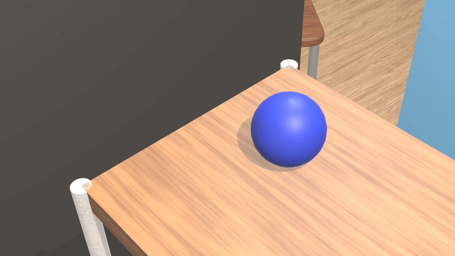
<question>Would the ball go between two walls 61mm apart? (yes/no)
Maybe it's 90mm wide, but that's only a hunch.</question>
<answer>yes</answer>
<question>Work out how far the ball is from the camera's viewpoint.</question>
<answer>about 283mm</answer>
